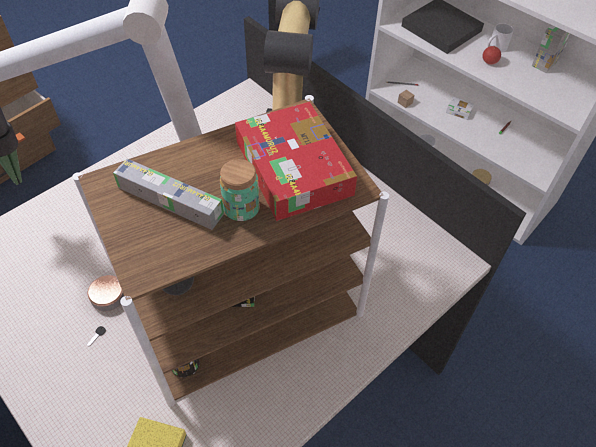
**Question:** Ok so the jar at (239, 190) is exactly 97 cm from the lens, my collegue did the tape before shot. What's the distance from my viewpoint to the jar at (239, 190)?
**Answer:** 97 cm.

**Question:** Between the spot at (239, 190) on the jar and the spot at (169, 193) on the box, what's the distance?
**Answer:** It comes to 13.3 cm.

